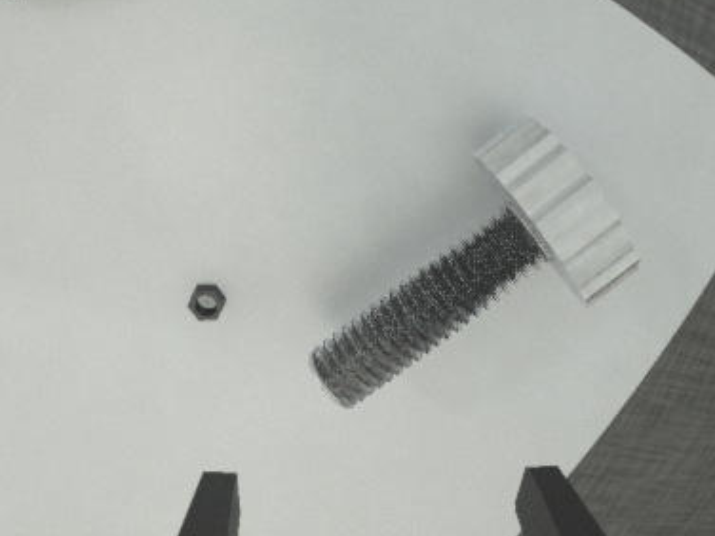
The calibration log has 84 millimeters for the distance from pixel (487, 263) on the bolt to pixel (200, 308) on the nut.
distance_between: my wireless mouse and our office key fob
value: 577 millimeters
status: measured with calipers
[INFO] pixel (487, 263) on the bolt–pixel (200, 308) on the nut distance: 84 millimeters.
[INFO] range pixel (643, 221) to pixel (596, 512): 129 millimeters.
